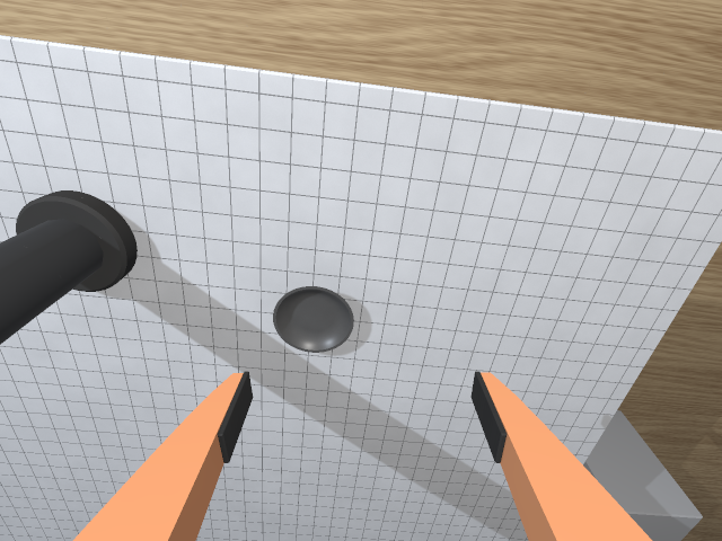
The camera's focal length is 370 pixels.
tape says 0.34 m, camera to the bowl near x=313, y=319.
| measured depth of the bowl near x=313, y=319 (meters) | 0.34 |
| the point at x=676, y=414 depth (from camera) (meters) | 1.38 |
